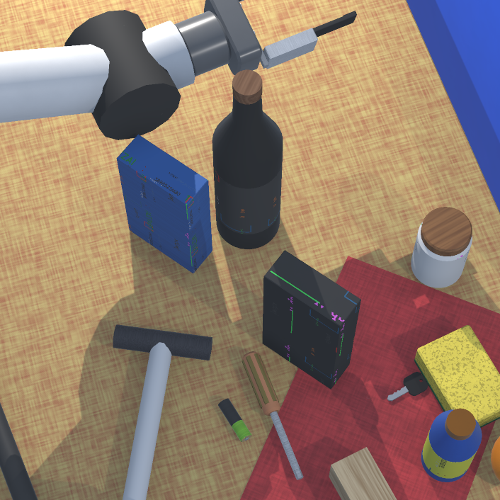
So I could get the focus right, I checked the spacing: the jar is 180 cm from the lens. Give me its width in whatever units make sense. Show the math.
Distance from the camera = 180.0 cm (given)
Endpoints: (417, 239), (466, 255)
Size in pixels = √((466 − 417)² + (255 − 239)²) = 52 px
Focal length ≈ 1370 px
Actual size = distance from the camera × size in pixels / focal length = 180.0 × 52 / 1370 = 6.8 cm
